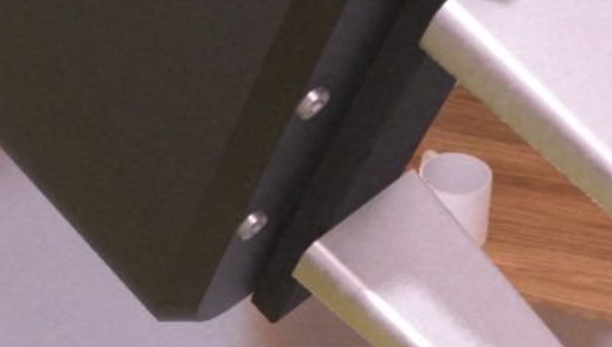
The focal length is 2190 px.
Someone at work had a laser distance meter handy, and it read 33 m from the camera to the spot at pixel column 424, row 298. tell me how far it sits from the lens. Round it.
Roughly 33 cm. The 33 m figure must have the wrong number or unit.

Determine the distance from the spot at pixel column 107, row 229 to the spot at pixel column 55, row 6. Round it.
4 cm.

